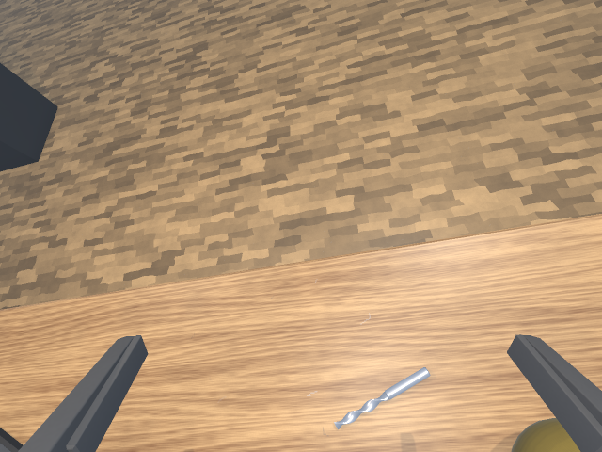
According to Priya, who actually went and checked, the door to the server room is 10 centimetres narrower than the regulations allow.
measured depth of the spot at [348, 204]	104 centimetres
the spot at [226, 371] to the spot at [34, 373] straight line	17 centimetres
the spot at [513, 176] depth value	94 centimetres
